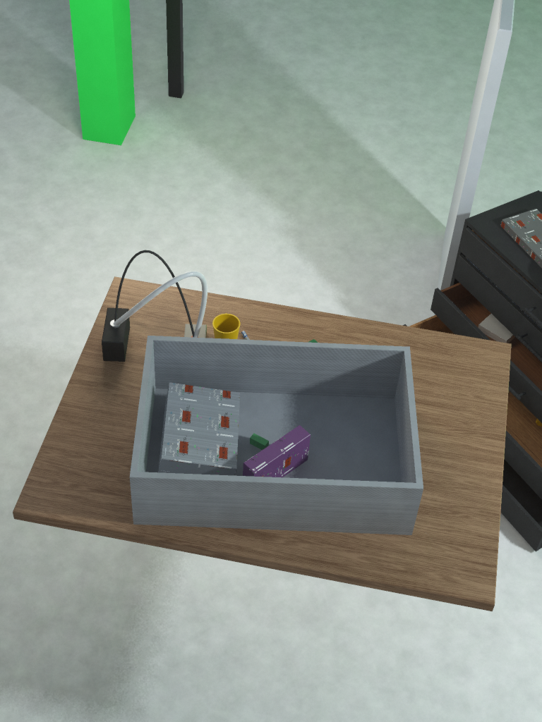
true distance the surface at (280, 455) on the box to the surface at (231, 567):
0.86 meters
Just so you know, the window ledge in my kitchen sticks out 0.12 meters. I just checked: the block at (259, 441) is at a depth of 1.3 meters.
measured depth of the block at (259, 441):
1.3 meters
